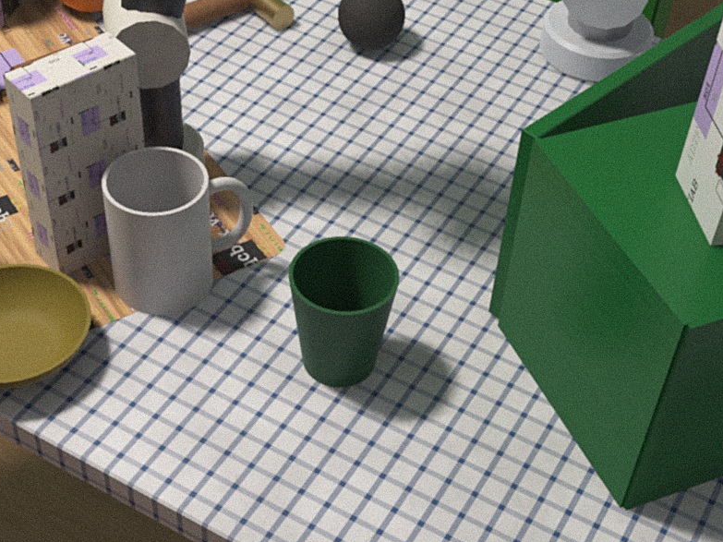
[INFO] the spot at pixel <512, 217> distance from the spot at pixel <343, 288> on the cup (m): 0.14
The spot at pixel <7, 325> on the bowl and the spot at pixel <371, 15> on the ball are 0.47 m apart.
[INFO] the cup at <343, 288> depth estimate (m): 0.93
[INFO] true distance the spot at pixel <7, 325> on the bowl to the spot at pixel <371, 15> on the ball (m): 0.47
